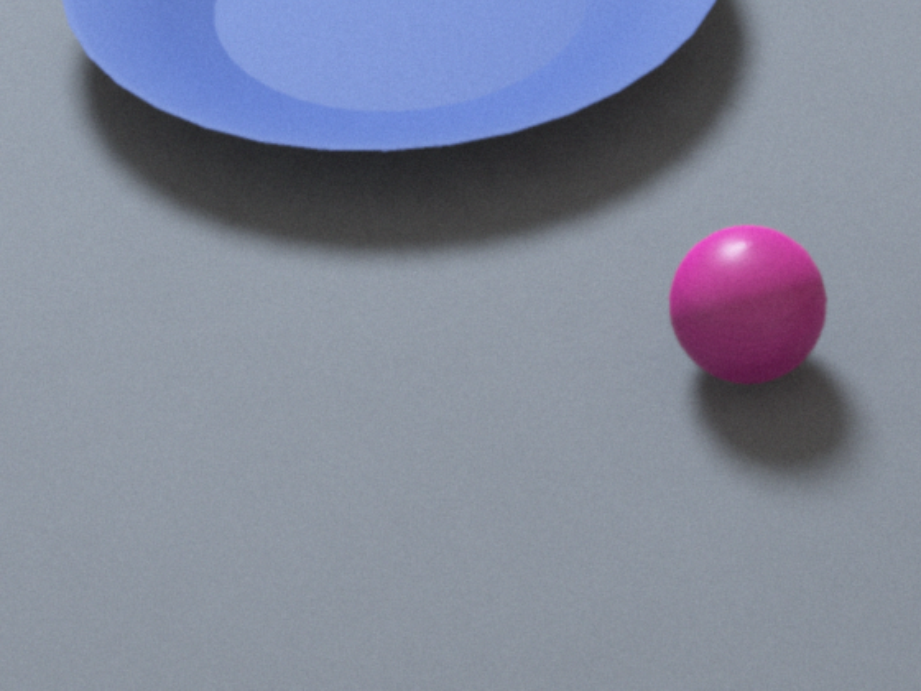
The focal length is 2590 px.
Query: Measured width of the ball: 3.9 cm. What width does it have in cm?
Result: The span of the ball from edge to edge is 3.9 cm.
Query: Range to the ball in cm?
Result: The z-distance from the camera to the ball is 63.6 cm.
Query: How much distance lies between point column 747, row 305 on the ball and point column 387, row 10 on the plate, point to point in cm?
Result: A straight line from point column 747, row 305 on the ball to point column 387, row 10 on the plate would be 20.2 cm long.
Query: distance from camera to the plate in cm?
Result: The plate sits 78.4 cm from the camera.
